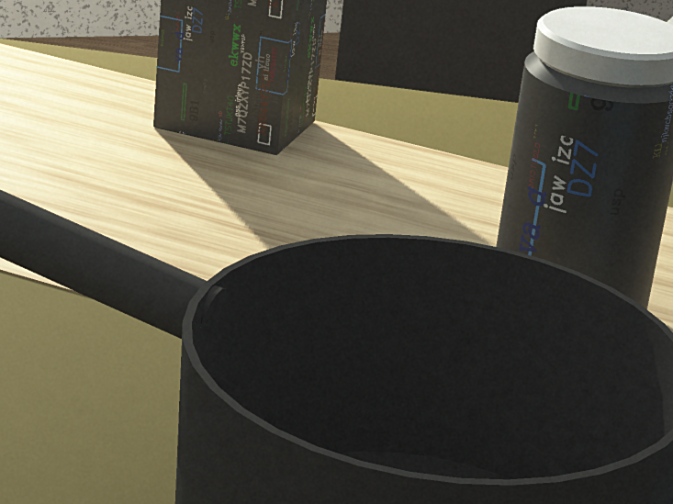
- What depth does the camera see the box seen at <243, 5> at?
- 93.8 centimeters.
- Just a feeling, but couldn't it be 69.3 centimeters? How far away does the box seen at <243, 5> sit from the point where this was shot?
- 93.8 centimeters.
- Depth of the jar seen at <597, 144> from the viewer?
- 75.3 centimeters.
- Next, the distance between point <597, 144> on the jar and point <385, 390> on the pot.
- 15.4 centimeters.
